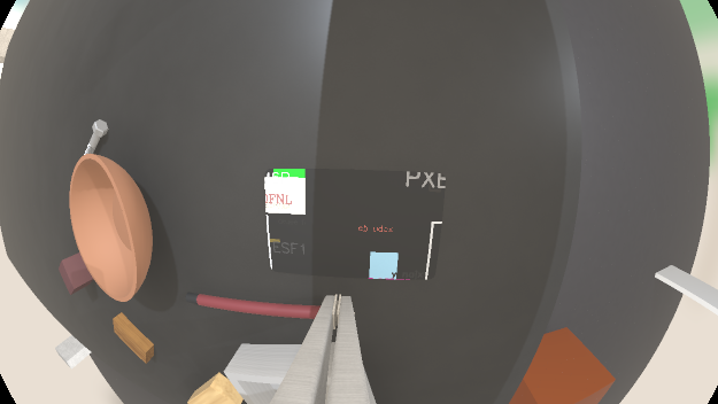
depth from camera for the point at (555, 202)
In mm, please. 110 millimetres
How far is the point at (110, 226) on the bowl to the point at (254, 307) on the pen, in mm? 137 millimetres
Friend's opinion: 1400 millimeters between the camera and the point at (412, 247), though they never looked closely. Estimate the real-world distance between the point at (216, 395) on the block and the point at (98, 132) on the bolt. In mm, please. 221 millimetres
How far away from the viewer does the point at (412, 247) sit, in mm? 117 millimetres
